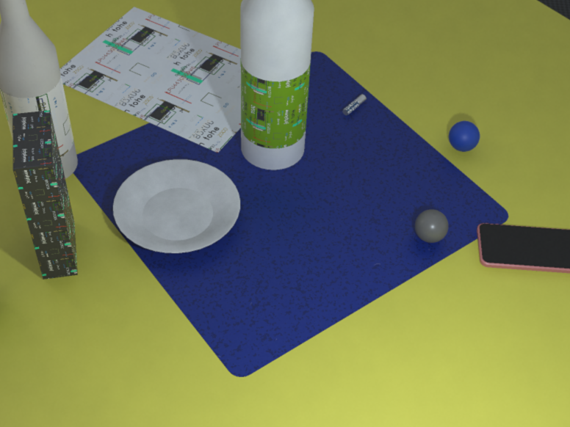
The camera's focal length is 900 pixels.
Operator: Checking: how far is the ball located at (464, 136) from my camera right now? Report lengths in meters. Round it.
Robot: That's 1.23 m.
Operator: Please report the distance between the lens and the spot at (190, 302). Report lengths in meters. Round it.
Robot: Around 1.08 m.
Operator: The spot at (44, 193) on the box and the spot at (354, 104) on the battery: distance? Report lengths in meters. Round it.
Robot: Estimated: 0.5 m.
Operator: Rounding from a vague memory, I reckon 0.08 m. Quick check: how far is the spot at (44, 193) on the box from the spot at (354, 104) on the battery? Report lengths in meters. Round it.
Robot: Around 0.5 m.
